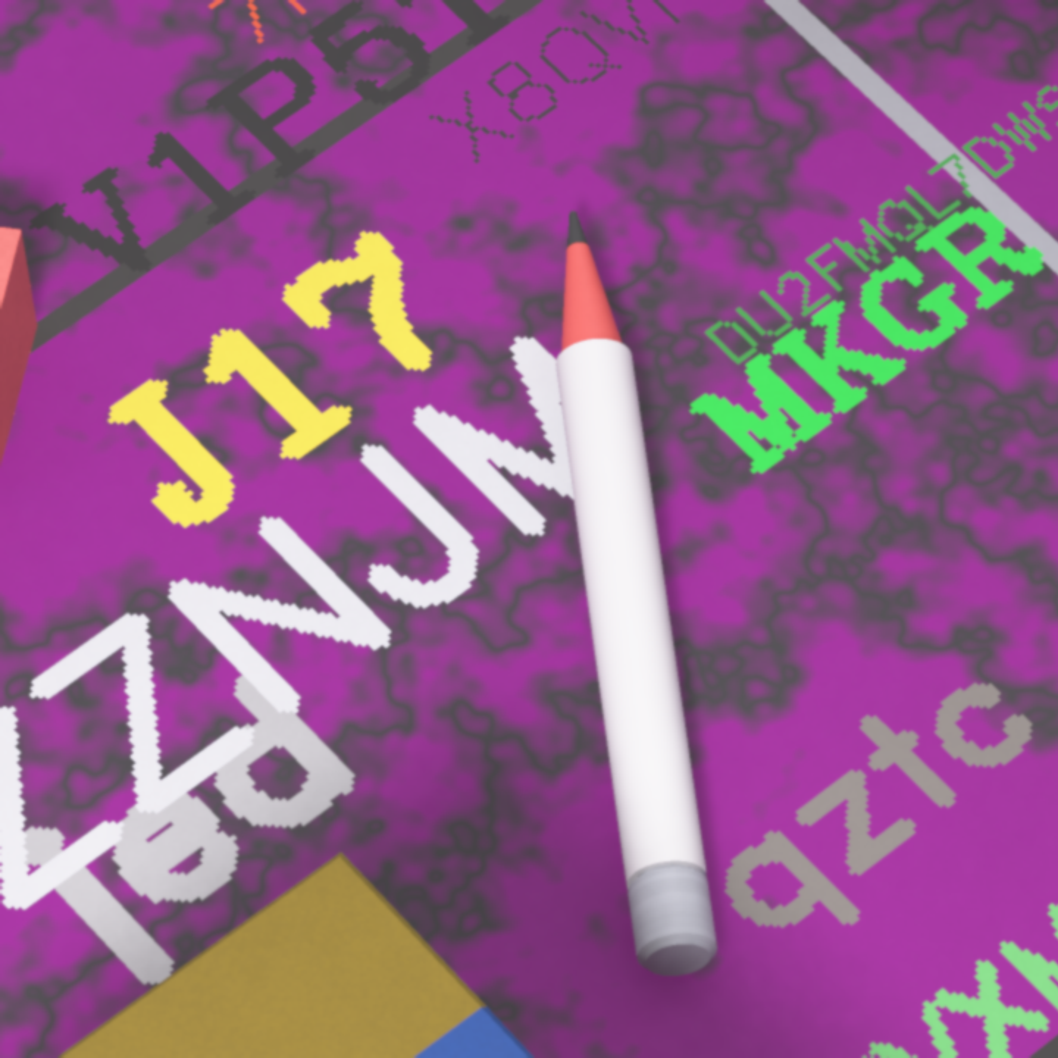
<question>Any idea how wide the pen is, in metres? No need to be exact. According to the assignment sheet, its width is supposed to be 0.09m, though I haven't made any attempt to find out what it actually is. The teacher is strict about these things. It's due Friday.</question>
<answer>0.01m or so.</answer>
